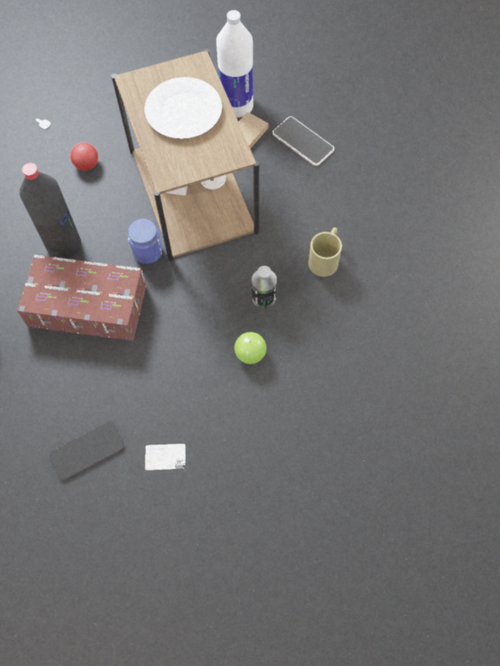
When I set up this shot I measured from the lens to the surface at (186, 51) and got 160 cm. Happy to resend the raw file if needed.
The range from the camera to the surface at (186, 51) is 160 cm.
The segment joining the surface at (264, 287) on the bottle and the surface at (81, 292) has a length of 31 cm.
